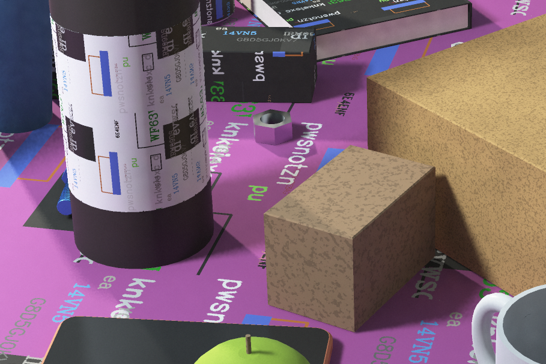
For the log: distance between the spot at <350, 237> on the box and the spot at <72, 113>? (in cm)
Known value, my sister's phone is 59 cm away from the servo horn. ~18.8 cm.
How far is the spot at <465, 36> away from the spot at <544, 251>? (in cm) ~39.4 cm.
